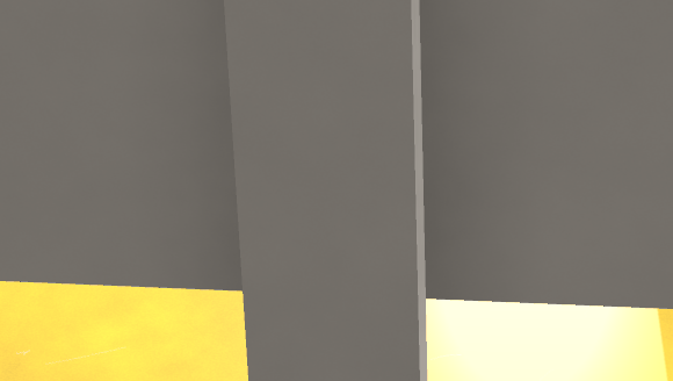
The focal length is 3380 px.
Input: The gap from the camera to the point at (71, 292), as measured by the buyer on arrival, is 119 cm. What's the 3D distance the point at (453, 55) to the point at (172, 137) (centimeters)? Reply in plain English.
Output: I get 8.6 centimetres.
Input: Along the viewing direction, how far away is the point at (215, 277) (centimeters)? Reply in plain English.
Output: Depth: 98.5 centimetres.
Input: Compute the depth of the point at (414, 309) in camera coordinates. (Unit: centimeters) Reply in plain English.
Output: The camera is 95.3 centimetres from the point at (414, 309).
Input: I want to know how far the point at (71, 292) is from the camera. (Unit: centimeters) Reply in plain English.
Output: Depth: 119 centimetres.
